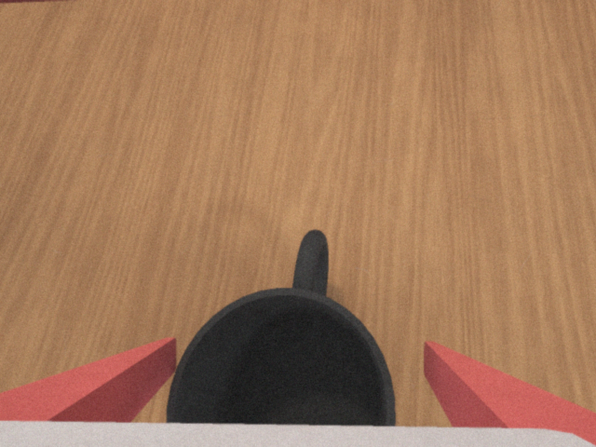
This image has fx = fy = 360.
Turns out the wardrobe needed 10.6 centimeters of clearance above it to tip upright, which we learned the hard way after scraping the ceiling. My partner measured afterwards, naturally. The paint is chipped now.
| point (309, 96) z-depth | 28.1 centimeters. |
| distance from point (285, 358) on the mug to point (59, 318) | 15.5 centimeters. |
